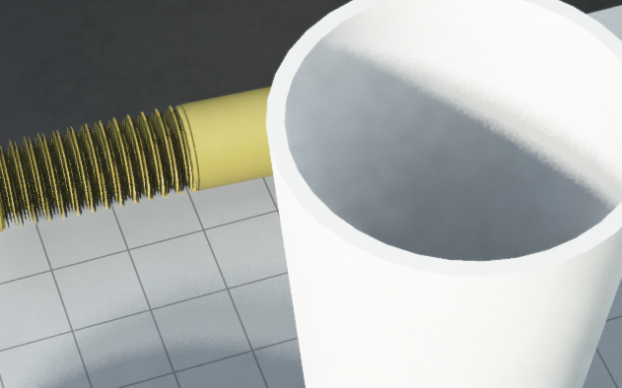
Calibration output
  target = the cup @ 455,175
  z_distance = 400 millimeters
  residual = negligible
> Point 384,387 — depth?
363 millimeters
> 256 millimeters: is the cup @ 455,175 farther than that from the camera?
yep
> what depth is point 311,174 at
377 millimeters
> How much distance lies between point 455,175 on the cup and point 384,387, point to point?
54 millimeters
